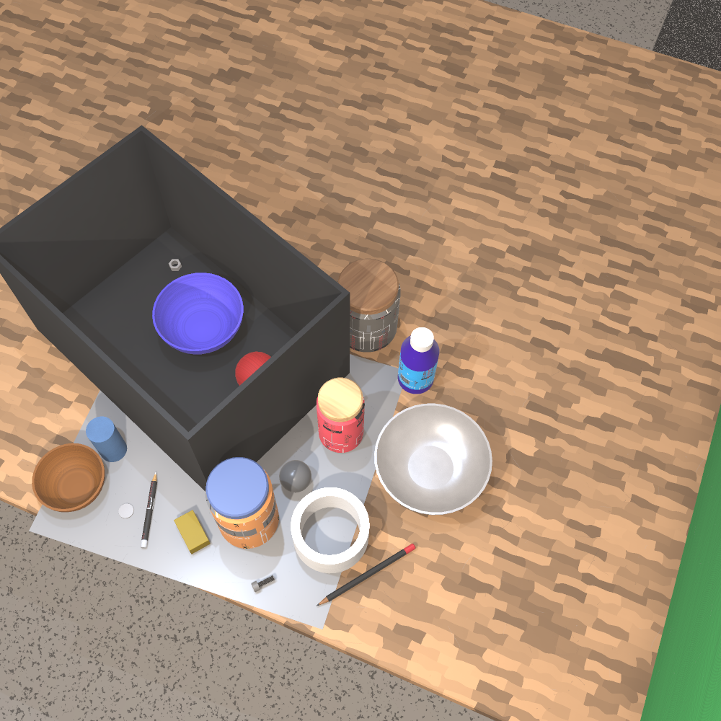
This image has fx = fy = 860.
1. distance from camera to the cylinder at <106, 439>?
110.2 cm, roughly.
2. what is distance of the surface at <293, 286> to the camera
I'd say 113.5 cm.
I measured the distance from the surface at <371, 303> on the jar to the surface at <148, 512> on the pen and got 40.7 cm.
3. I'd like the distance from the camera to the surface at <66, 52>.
The depth is 152.9 cm.
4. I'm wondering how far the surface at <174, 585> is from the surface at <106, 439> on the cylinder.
Straight line: 101.9 cm.
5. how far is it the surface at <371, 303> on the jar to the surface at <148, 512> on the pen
40.7 cm, as you mentioned.
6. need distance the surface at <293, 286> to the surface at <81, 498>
40.3 cm
